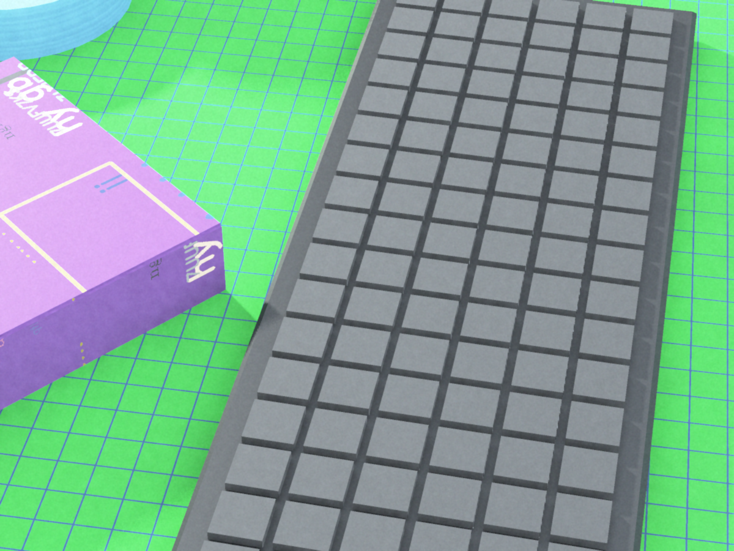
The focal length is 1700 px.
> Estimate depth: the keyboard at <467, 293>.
0.562 metres
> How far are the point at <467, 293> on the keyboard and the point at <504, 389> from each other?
0.046 metres
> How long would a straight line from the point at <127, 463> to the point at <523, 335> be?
0.131 metres
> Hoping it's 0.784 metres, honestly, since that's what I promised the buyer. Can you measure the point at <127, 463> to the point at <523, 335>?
0.131 metres
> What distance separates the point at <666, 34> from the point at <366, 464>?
0.26 metres
